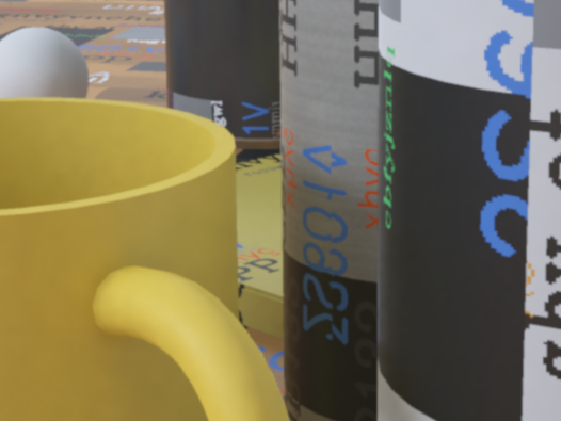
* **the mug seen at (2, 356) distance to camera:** 0.221 metres
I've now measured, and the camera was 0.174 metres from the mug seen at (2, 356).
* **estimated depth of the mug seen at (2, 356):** 0.174 metres
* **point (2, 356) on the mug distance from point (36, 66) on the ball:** 0.302 metres
